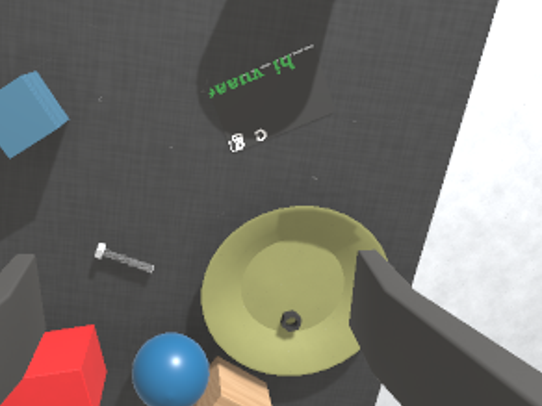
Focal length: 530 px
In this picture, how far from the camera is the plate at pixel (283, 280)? approximately 466mm
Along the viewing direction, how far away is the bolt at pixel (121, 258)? approximately 432mm
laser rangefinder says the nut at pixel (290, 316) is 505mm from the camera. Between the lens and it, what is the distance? 505mm
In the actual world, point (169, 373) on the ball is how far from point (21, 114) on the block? approximately 245mm
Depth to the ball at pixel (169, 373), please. approximately 445mm
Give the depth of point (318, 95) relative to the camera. approximately 457mm
